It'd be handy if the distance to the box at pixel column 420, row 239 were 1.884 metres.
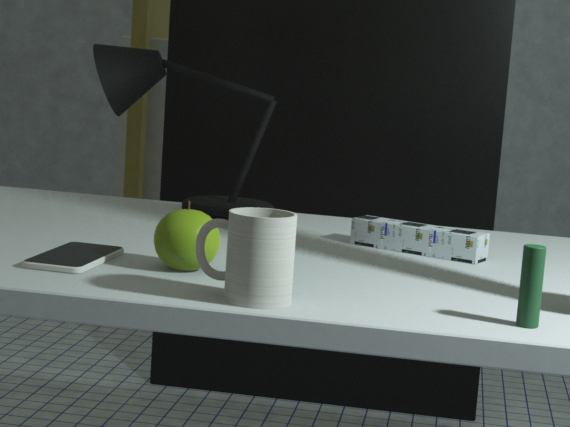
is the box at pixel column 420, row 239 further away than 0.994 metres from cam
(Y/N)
Y
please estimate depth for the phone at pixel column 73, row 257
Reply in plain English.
Measured from the camera, the phone at pixel column 73, row 257 is 1.331 metres away.
